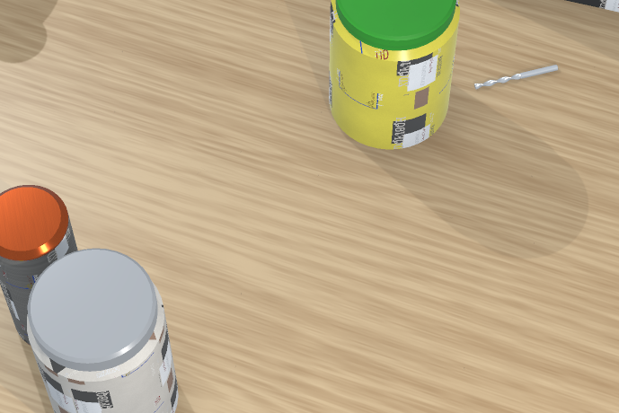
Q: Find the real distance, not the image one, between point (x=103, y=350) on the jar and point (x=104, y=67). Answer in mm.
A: 330
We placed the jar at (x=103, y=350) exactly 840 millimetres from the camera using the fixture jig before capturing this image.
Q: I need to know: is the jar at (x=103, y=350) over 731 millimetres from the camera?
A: Yes.
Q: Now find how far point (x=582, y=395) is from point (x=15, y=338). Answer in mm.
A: 346
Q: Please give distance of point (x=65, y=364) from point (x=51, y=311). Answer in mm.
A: 29
